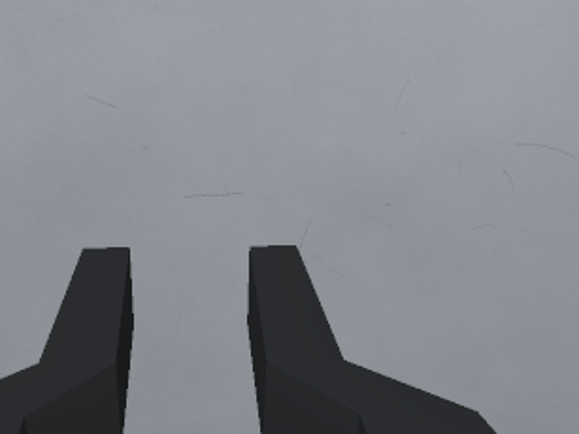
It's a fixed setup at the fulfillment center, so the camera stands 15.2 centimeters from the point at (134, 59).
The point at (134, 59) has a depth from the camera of 15.2 centimeters.
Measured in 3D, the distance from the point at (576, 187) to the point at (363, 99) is 5.4 centimeters.
